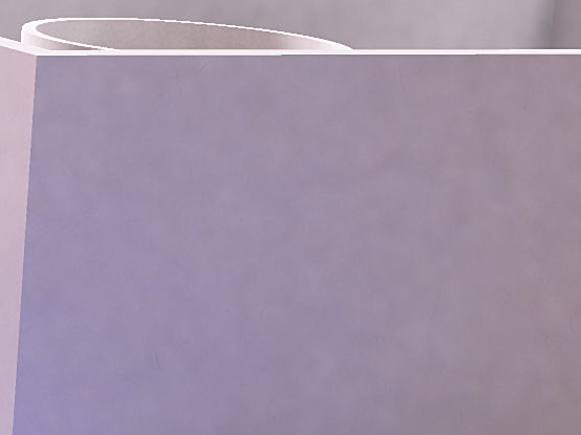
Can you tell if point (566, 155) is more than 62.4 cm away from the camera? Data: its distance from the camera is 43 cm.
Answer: No
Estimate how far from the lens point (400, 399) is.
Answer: Approx. 41.8 cm
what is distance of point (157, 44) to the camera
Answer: Approx. 52.1 cm
